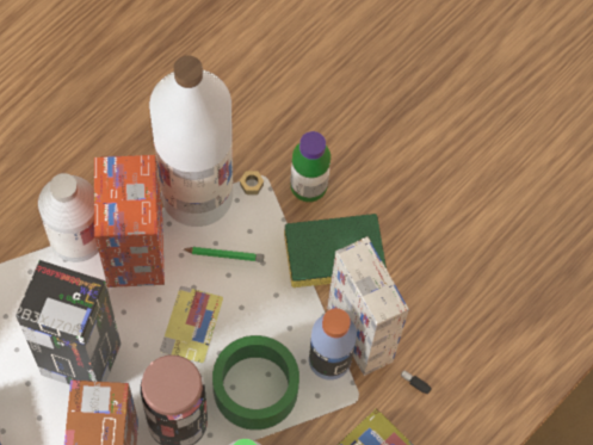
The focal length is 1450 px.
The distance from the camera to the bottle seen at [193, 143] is 1.5 m.
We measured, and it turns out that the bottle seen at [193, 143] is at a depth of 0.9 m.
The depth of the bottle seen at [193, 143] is 0.9 m.
